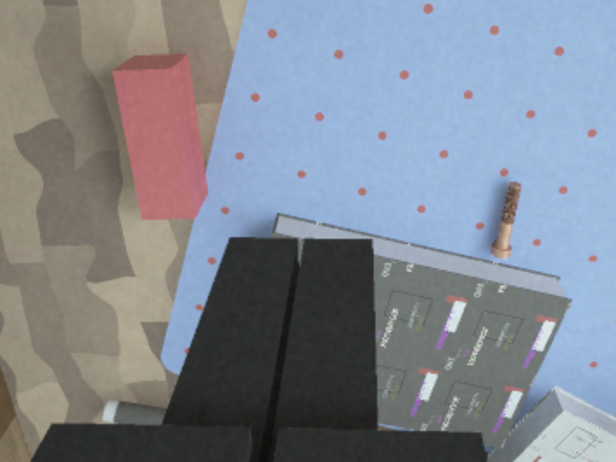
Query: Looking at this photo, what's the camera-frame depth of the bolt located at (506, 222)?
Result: Approximately 371mm
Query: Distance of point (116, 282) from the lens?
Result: Approximately 426mm
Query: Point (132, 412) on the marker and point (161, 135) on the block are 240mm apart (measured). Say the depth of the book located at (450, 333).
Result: Approximately 418mm
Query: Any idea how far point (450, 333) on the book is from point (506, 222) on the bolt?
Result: Approximately 83mm
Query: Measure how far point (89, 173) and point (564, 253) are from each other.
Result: Approximately 318mm
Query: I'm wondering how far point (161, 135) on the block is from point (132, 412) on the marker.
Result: 240mm
